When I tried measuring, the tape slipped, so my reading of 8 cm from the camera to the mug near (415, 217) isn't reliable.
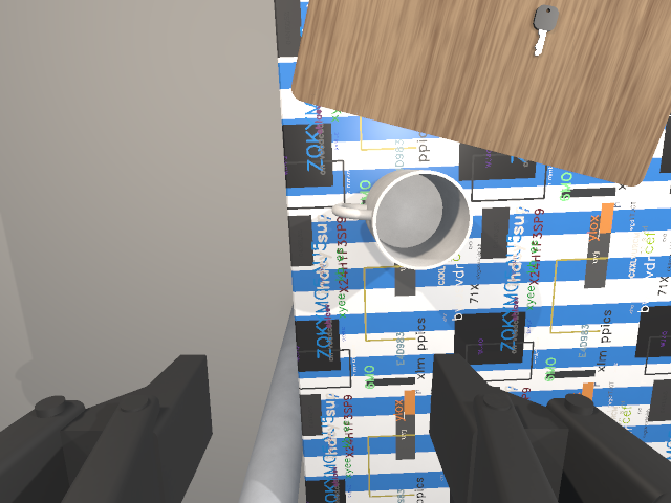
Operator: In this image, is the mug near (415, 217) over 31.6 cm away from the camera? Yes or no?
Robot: yes
